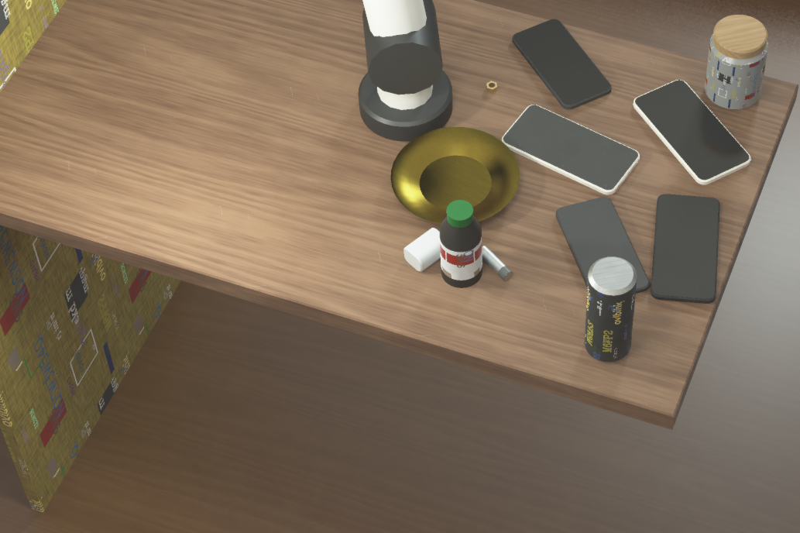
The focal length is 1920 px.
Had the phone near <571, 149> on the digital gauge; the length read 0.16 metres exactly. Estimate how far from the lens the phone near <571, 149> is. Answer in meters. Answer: 2.35 metres.
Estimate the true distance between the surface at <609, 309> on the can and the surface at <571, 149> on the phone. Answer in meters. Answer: 0.33 metres.
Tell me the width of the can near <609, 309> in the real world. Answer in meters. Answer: 0.05 metres.
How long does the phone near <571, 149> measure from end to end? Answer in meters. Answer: 0.16 metres.
